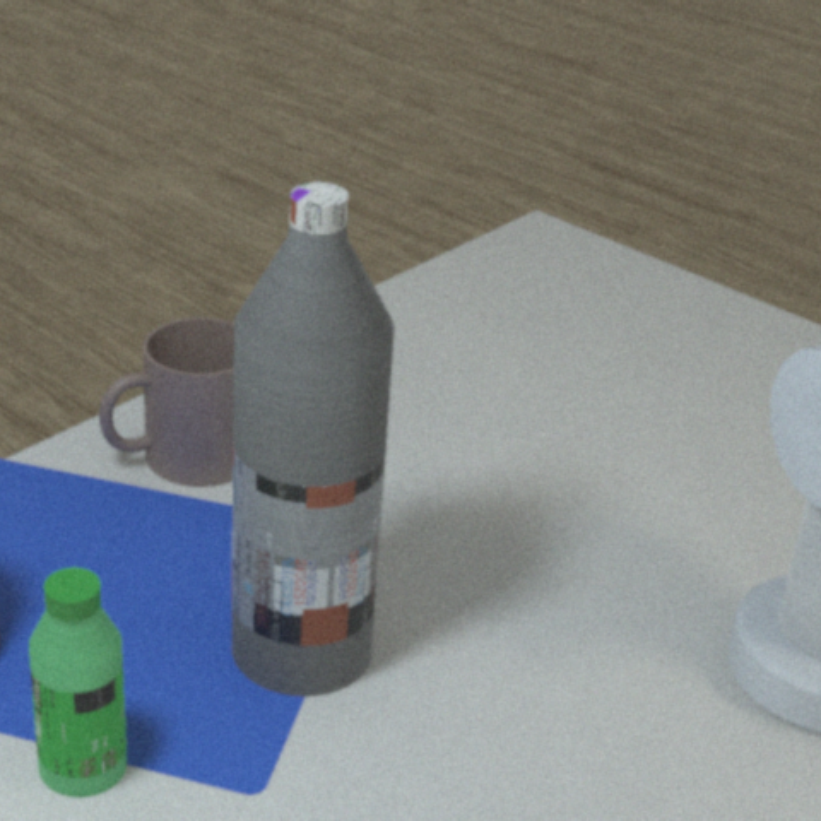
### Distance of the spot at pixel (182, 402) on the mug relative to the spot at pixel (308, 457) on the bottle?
25.5 centimetres

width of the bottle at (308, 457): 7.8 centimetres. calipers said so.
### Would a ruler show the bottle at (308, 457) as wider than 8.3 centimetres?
no

